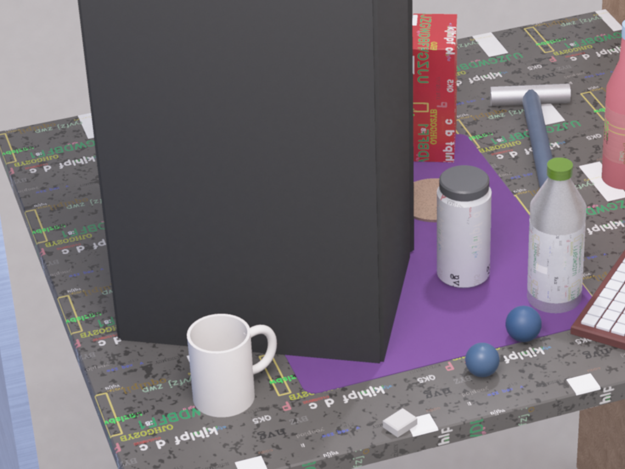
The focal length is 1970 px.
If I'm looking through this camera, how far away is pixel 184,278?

~2.29 meters

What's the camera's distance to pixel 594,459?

~3.43 meters

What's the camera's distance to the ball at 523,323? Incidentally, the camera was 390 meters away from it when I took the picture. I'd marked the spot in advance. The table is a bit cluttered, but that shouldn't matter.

Roughly 2.3 meters. The 390 meters figure must have the wrong number or unit.

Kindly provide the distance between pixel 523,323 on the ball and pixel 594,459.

~1.19 meters

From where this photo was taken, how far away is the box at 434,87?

~2.58 meters

